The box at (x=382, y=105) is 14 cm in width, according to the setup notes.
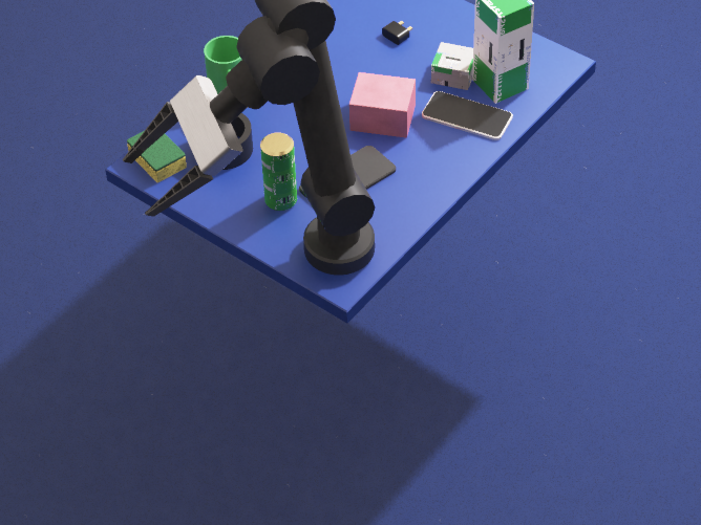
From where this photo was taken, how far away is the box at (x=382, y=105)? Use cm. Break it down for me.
Physical size: about 14.0 cm (as stated)
Endpoints: (351, 101), (413, 108)
Size in the image = sqrt((413 - 351)^2 + (108 - 101)^2) = 62 px
Focal length: about 1710 px
Distance = focal length * physical size / size in the image = 1710 * 14.0 / 62 = 386.1 cm
